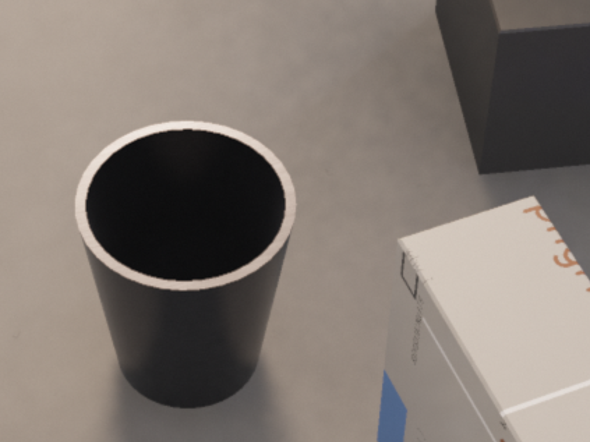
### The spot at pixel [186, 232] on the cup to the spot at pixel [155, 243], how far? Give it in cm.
1.1 centimeters

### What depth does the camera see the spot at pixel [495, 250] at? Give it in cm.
52.4 centimeters

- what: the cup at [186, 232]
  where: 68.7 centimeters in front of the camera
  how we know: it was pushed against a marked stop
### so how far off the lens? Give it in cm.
68.7 centimeters

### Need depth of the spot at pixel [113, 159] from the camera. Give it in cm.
65.2 centimeters

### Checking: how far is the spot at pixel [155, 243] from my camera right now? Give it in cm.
68.7 centimeters

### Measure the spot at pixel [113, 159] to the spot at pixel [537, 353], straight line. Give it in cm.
19.4 centimeters

